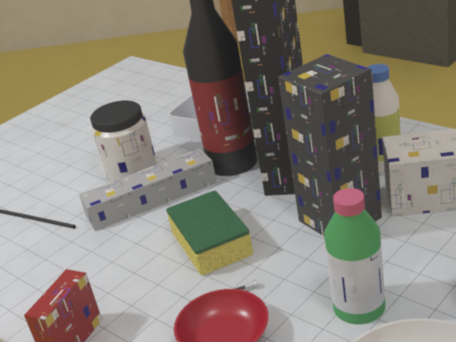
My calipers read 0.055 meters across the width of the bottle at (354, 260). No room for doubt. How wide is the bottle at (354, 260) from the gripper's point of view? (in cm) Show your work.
Real size: about 5.5 cm (from the question)
So the width is 5.5 cm.
